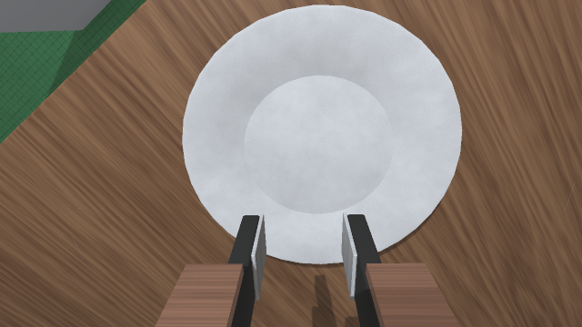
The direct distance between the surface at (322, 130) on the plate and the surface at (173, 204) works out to 0.158 meters.
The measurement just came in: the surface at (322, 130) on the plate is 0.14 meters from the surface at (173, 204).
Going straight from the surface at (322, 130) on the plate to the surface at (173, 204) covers 0.14 meters.
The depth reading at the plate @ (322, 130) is 0.219 meters.
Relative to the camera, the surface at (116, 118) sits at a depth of 0.225 meters.
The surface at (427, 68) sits 0.187 meters from the camera.
